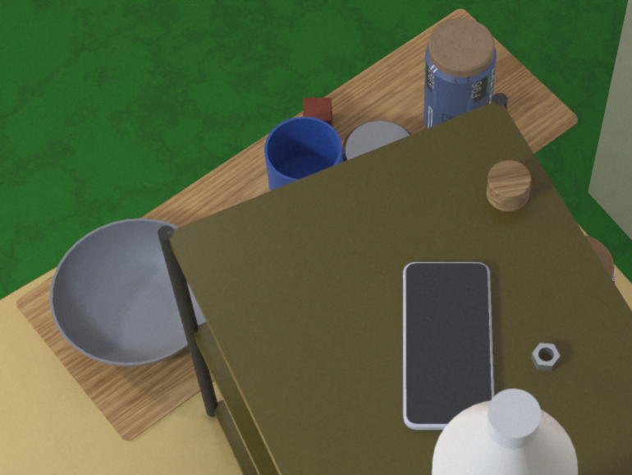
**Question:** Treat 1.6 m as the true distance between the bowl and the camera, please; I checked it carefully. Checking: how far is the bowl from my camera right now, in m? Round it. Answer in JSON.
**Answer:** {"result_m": 1.6}

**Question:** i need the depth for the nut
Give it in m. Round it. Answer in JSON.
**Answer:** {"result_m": 1.2}

